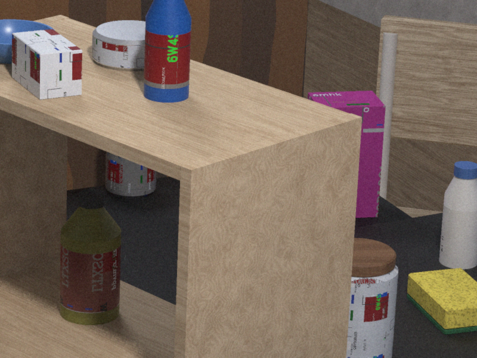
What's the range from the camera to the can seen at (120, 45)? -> about 2.22 metres
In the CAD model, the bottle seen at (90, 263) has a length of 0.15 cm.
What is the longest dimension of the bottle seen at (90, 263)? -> That 0.15 cm doesn't fit this picture. I'd estimate 0.15 metres.
